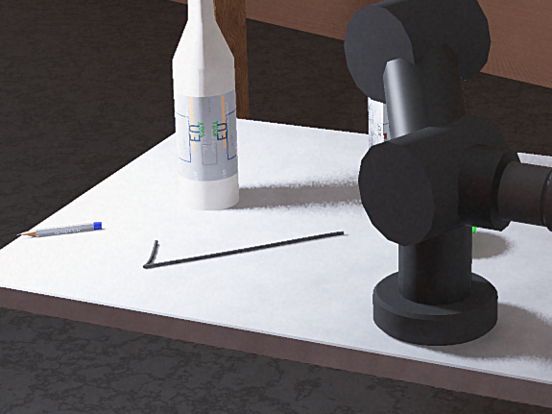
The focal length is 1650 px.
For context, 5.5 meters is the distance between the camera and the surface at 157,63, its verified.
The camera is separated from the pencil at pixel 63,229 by 2.28 meters.
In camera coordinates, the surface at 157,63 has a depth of 5.5 meters.
